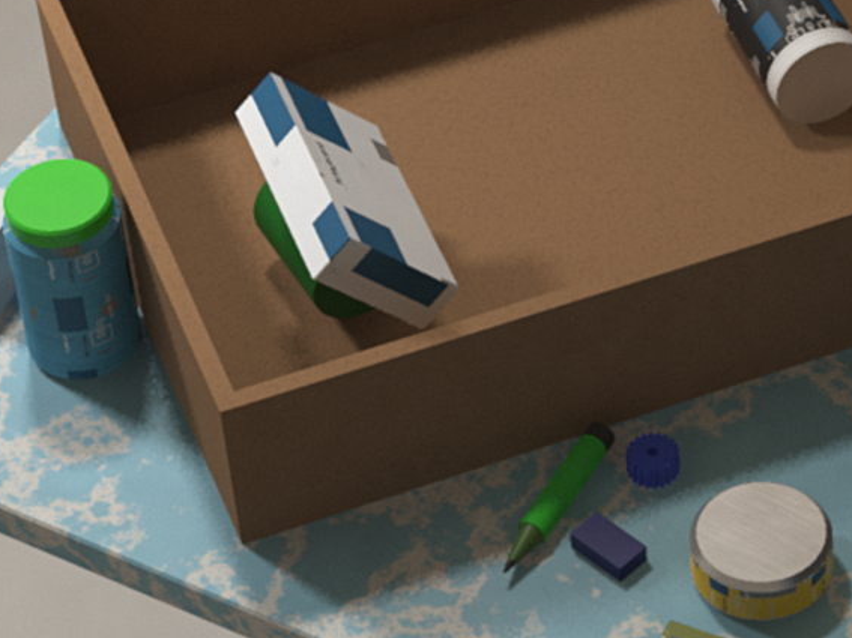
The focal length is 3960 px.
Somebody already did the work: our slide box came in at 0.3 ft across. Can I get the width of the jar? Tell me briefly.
The width of the jar is 0.2 ft.

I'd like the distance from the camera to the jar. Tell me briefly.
The depth of the jar is 7.9 ft.

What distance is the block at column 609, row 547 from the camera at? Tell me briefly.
Along the camera's viewing axis, the block at column 609, row 547 is 7.8 ft out.

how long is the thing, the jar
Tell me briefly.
Along its longest axis, the jar measures 0.5 ft.

